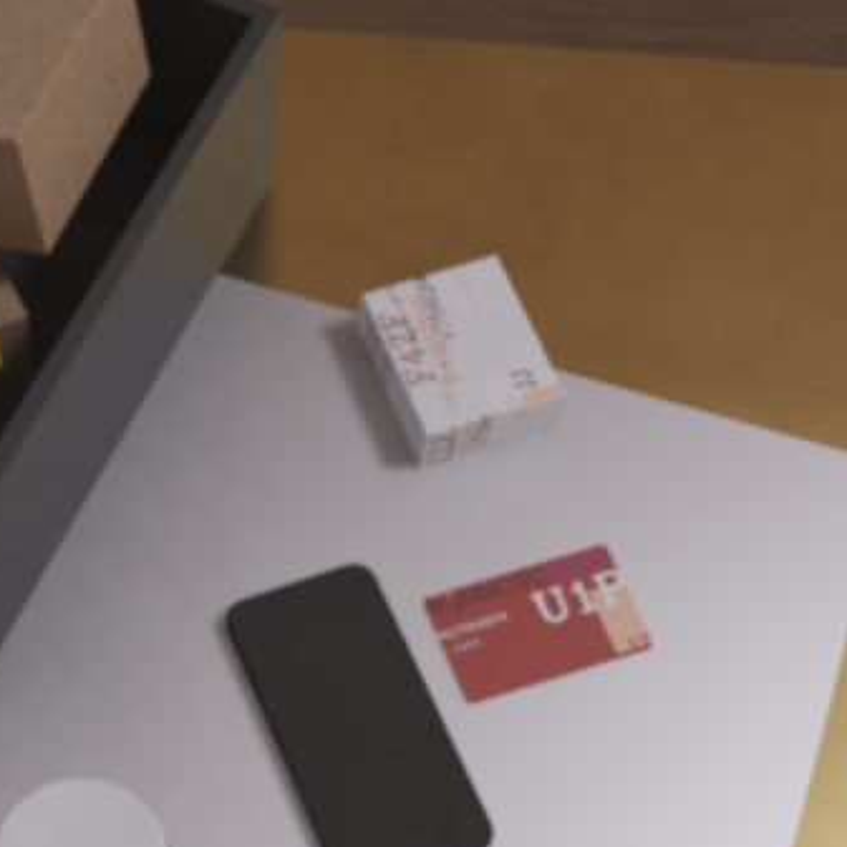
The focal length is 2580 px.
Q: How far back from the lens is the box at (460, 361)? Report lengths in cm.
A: 114 cm
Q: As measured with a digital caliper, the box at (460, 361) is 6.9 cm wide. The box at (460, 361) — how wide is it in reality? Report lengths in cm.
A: 6.9 cm
